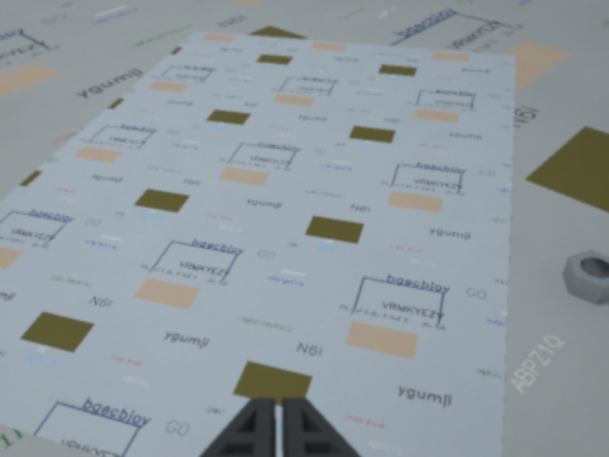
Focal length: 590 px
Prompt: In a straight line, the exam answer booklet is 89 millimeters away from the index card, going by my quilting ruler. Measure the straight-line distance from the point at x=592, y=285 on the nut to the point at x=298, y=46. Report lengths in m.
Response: 0.246

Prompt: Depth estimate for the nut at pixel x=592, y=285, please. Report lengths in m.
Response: 0.195

